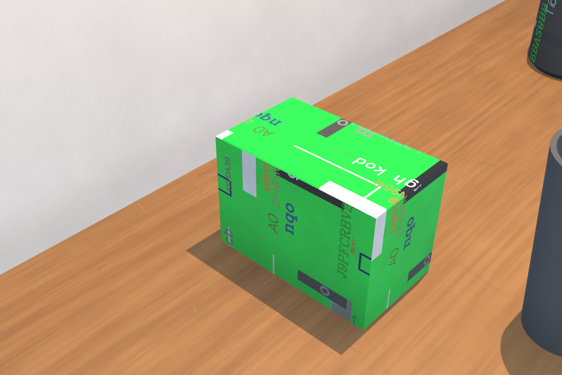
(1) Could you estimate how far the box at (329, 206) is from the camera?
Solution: Roughly 34.7cm from the viewpoint.
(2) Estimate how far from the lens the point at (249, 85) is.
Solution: It's 56.5cm away.
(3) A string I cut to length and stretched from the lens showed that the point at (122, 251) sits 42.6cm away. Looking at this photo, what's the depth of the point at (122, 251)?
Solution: I'll go with the given 42.6cm.
